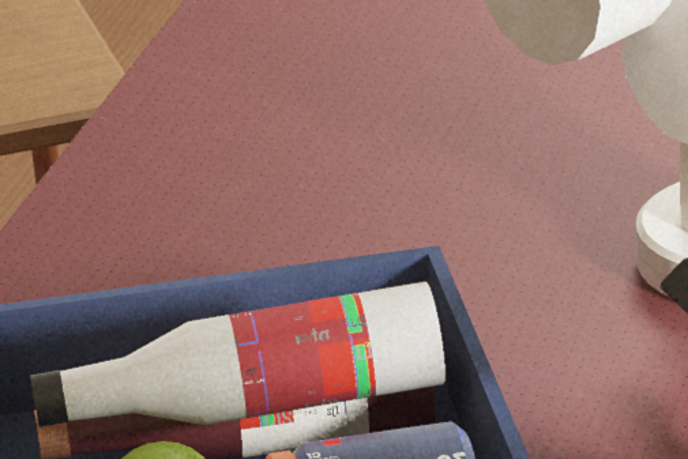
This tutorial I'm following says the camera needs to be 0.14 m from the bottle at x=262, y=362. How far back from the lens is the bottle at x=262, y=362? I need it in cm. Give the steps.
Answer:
Real span ≈ 5.9 cm
Edges: (228, 315), (245, 417)
Span in pixels = √((245 - 228)² + (417 - 315)²) = 103 px
Focal length ≈ 2890 px
Distance = focal length · real span / span in pixels = 2890 · 5.9 / 103 = 165.5 cm
